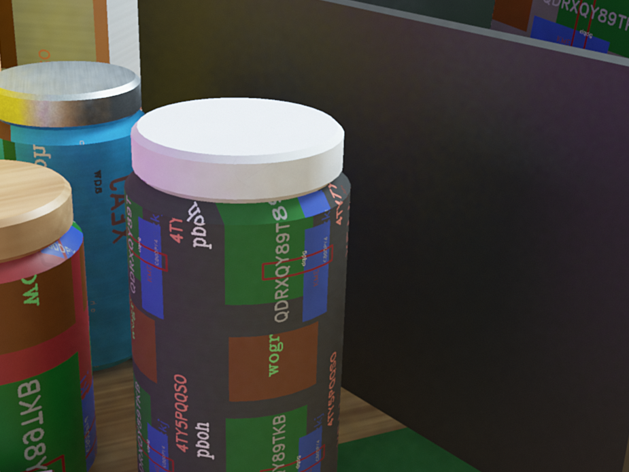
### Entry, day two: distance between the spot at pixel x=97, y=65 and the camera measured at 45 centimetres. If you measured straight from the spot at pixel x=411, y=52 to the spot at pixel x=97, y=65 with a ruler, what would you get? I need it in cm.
Approximately 15.9 centimetres

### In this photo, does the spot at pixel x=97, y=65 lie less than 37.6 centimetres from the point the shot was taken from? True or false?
False

